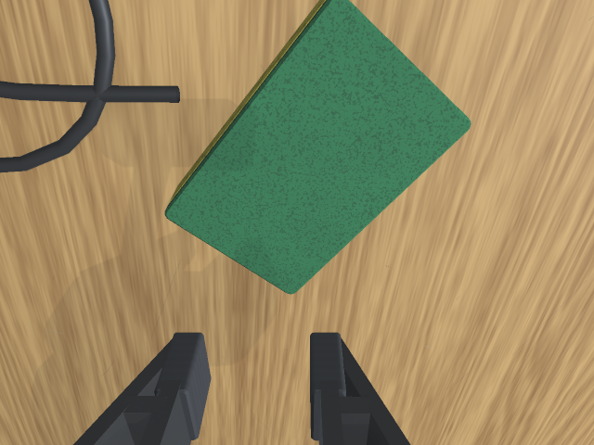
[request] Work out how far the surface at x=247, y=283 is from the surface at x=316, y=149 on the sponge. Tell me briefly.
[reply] Around 10 cm, point to point.
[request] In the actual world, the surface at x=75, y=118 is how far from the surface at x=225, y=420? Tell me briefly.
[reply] 22.3 cm
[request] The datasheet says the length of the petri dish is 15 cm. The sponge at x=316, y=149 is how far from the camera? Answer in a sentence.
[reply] The camera is 17.3 cm from the sponge at x=316, y=149.
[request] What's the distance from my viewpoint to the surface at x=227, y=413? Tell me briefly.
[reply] About 30.1 cm from the camera.
